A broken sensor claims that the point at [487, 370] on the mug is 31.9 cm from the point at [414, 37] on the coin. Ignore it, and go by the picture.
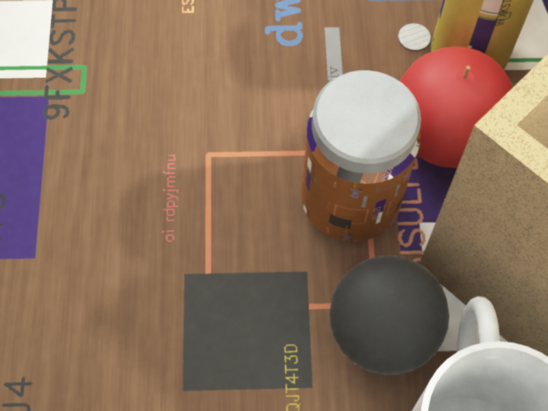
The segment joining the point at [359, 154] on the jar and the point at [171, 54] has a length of 20.4 cm.
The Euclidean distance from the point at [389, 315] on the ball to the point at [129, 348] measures 15.9 cm.
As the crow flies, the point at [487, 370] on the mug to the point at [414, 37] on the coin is 25.7 cm.
